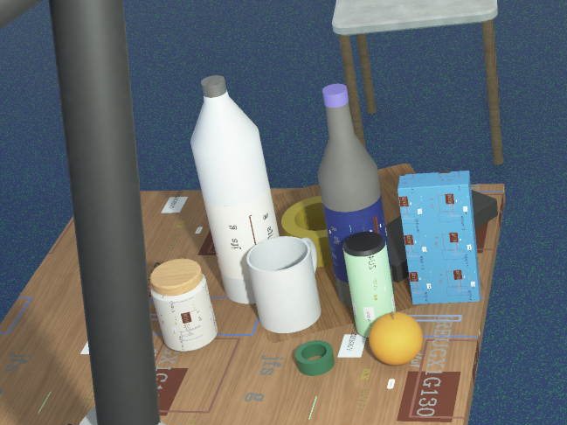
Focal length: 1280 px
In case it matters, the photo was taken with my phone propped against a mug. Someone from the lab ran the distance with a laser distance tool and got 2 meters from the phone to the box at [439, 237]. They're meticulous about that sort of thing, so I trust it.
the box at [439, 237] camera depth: 2 meters
